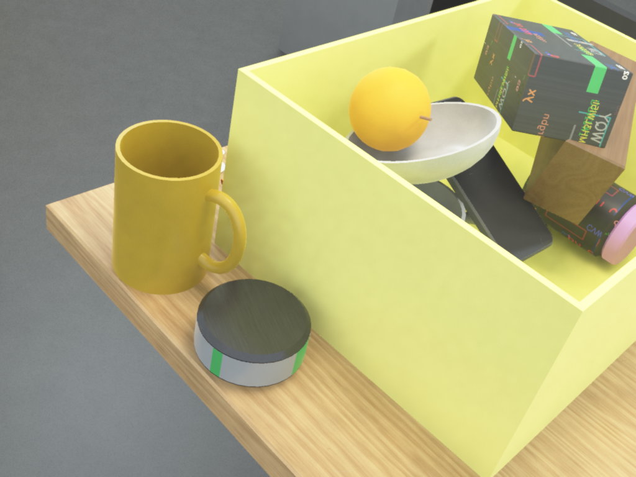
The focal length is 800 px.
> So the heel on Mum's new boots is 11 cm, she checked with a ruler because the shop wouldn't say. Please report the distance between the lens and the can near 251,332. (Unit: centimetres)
57.6
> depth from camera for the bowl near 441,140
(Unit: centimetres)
65
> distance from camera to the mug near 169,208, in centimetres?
58.2
